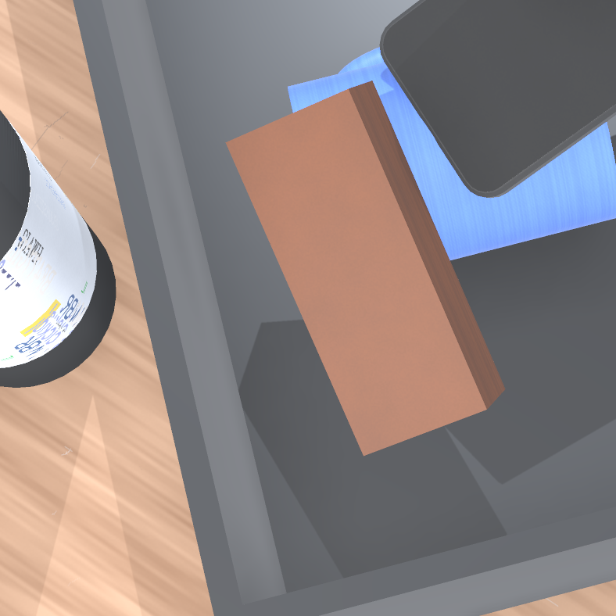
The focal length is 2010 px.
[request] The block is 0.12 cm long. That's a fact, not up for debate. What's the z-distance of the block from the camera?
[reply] 0.697m
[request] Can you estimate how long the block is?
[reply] About 0.12m, going by the photo. Is 0.12 cm a typo?
